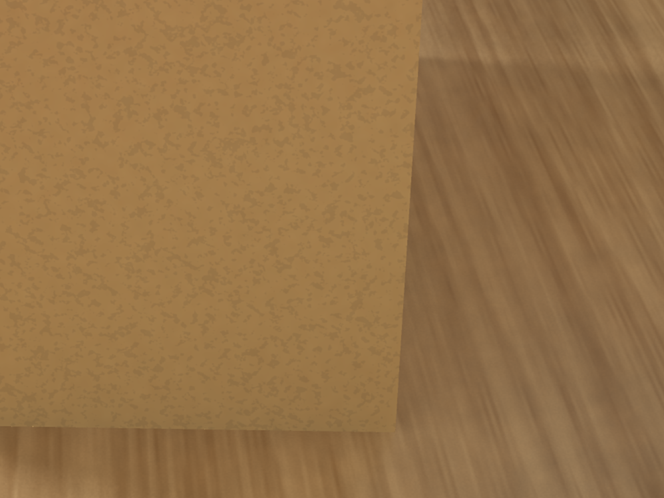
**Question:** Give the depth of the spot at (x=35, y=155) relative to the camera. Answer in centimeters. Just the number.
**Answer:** 54.8

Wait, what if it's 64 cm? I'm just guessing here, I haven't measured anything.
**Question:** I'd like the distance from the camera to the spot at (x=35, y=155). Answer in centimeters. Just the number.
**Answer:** 54.8

